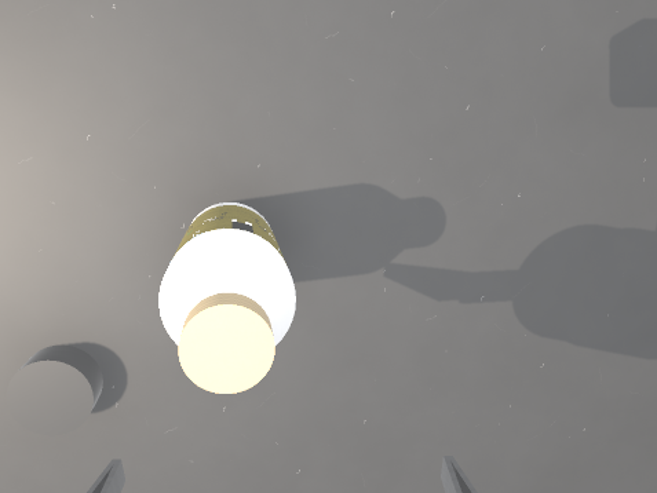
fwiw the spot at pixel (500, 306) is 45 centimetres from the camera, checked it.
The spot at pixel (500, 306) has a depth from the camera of 45 centimetres.
